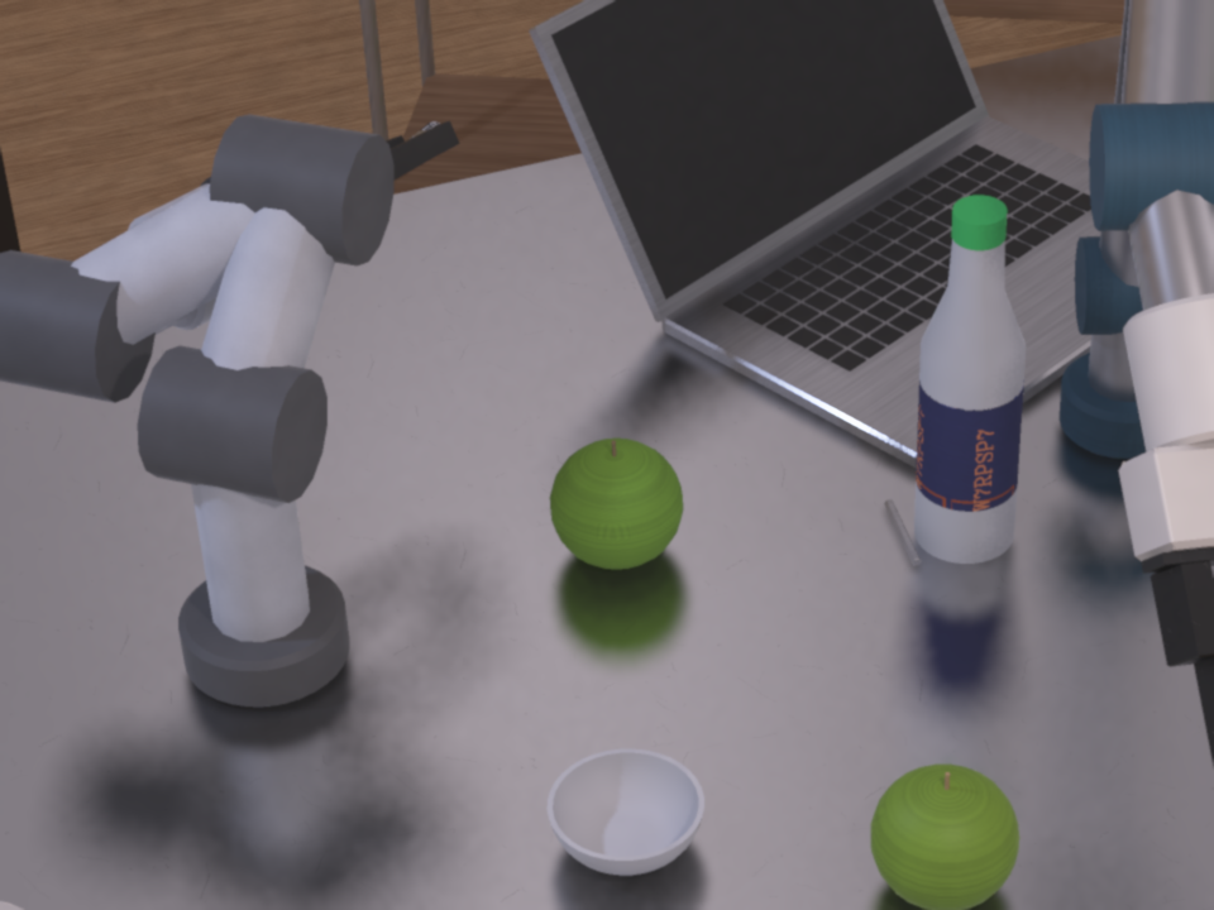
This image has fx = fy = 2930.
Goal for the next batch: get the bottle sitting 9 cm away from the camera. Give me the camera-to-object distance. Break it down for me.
Actual size ≈ 6.0 cm
Edges: (919, 376), (1024, 382)
Apparent size = sqrt((1024 - 919)^2 + (382 - 376)^2) = 105 px
Distance = focal length * actual size / apparent size = 2930 * 6.0 / 105 = 167.4 cm
